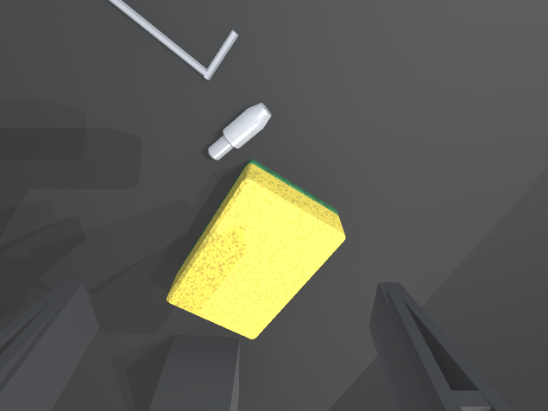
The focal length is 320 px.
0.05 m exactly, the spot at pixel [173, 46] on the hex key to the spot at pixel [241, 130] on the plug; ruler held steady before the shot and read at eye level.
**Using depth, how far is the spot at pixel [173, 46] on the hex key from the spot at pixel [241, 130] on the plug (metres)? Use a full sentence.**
The 3D distance between the spot at pixel [173, 46] on the hex key and the spot at pixel [241, 130] on the plug comes to 0.05 m.

